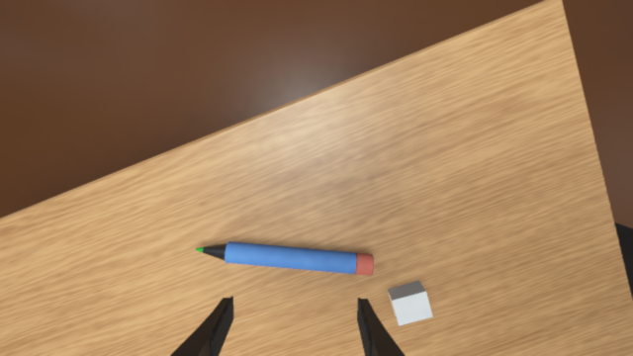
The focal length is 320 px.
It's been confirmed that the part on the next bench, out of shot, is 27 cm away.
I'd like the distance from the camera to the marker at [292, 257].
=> approx. 24.2 cm
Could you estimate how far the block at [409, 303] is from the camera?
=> approx. 24.7 cm
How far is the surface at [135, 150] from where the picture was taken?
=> approx. 91 cm
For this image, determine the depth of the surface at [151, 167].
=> approx. 24.6 cm
